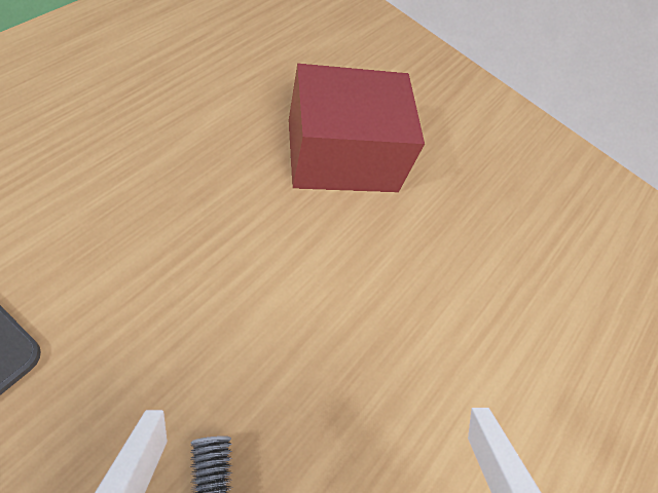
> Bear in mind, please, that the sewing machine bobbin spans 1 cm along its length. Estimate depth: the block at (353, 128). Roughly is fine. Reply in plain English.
The z-distance from the camera to the block at (353, 128) is 29 cm.
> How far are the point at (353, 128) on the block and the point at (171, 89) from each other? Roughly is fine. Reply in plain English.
Measured in 3D, the distance from the point at (353, 128) on the block to the point at (171, 89) is 15 cm.
